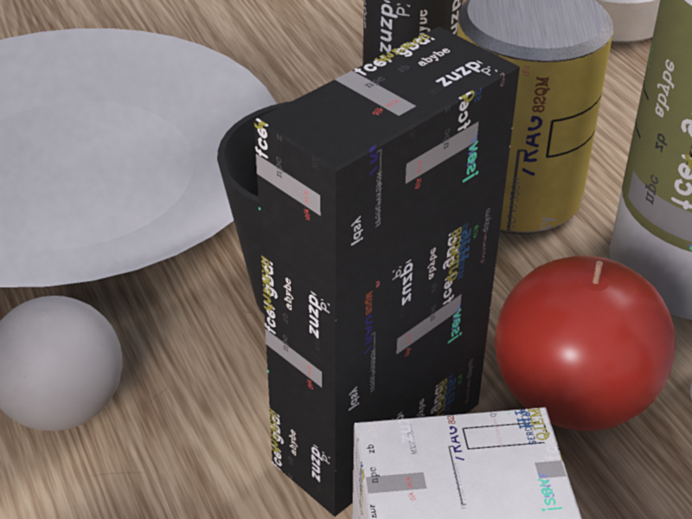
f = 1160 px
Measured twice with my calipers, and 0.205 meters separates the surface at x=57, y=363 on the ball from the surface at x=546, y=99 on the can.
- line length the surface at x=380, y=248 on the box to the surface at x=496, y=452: 0.067 meters.
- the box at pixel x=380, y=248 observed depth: 0.318 meters.
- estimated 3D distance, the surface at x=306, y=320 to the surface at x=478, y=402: 0.107 meters.
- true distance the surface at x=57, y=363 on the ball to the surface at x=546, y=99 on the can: 0.205 meters.
